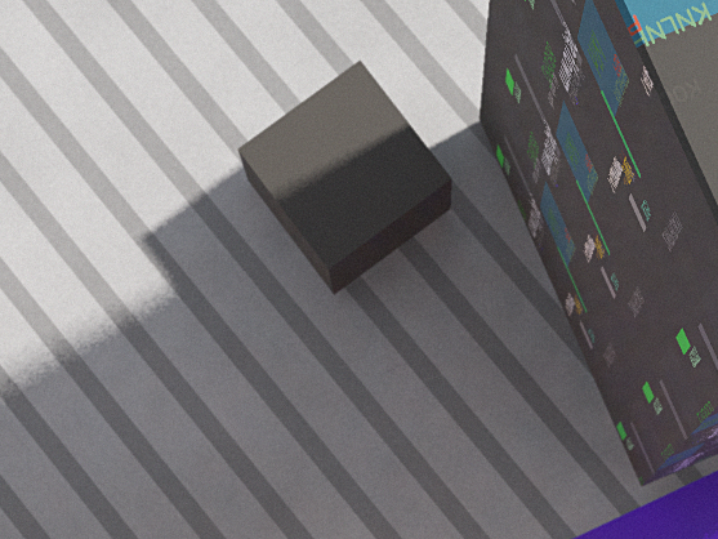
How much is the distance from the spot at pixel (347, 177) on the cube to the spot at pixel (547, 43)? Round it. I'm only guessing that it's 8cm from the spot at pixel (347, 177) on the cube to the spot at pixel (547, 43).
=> approximately 9cm
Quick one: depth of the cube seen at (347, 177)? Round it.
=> approximately 42cm
